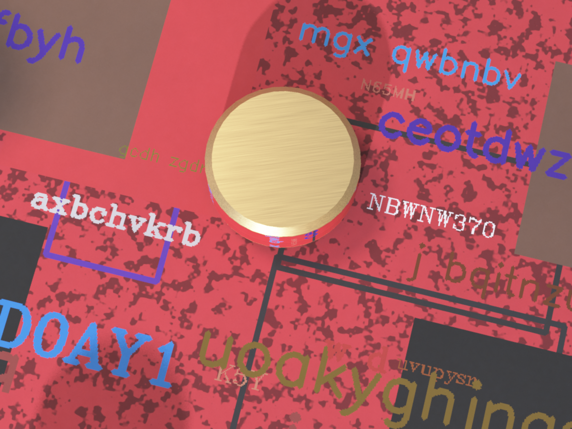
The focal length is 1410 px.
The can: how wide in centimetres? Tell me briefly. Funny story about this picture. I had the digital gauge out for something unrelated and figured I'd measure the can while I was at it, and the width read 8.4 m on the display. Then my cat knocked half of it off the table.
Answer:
It looks closer to 8.4cm, so I'd double-check that 8.4 m.
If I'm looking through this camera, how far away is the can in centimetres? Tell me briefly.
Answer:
The can sits about 76.2cm away.
